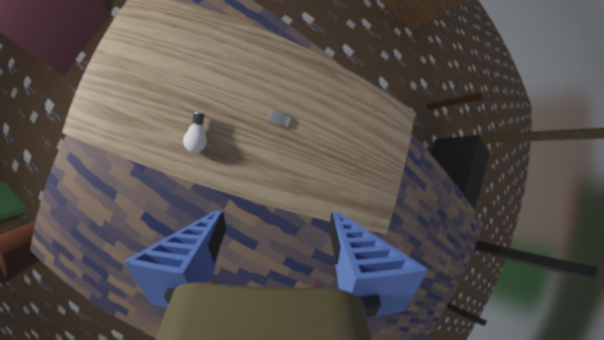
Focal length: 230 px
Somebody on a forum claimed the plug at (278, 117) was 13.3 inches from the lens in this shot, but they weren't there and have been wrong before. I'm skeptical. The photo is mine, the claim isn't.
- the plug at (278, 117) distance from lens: 12.6 inches
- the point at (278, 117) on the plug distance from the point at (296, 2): 54.8 inches
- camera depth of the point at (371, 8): 57.9 inches
